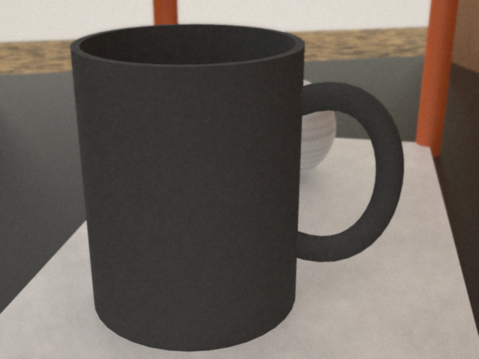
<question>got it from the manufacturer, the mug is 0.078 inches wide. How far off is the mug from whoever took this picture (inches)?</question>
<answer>About 8.2 inches</answer>
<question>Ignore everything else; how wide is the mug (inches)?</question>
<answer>I think there's been a mix-up: it looks like 4.4 inches, not 0.078 inches.</answer>
